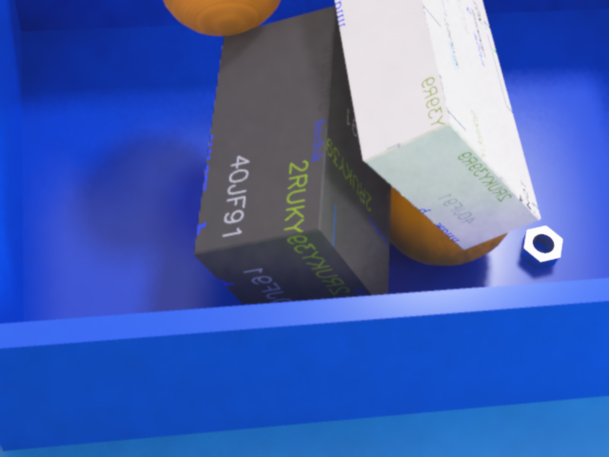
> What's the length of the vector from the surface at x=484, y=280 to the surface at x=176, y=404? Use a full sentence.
The distance from the surface at x=484, y=280 to the surface at x=176, y=404 is 18.6 centimeters.
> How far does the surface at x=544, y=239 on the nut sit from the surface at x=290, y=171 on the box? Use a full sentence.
A string stretched from the surface at x=290, y=171 on the box to the surface at x=544, y=239 on the nut would measure 18.8 centimeters.
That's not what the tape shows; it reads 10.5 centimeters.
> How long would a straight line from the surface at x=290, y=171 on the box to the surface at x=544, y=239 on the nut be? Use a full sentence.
The distance from the surface at x=290, y=171 on the box to the surface at x=544, y=239 on the nut is 10.5 centimeters.
